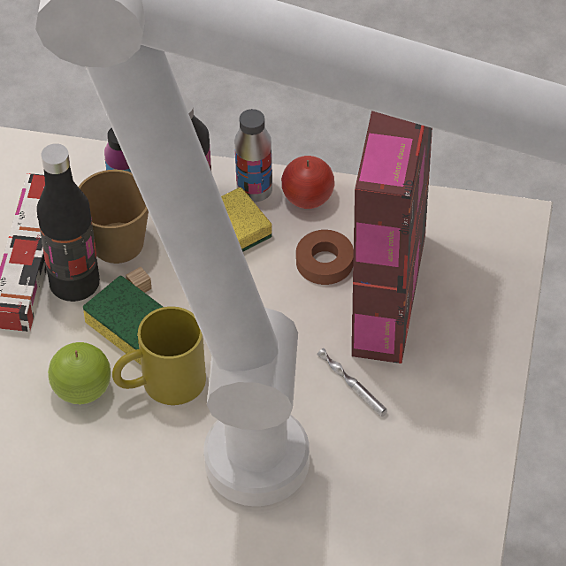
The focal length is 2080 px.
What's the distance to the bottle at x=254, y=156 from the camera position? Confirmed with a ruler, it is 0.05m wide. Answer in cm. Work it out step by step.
True span = 5.0 cm (as stated)
Opposite edges: (235, 155), (271, 154)
Span in pixels = sqrt((271 - 235)^2 + (155 - 154)^2) = 36 px
Depth = focal length * true span / span in pixels = 2080 * 5.0 / 36 = 288.9 cm
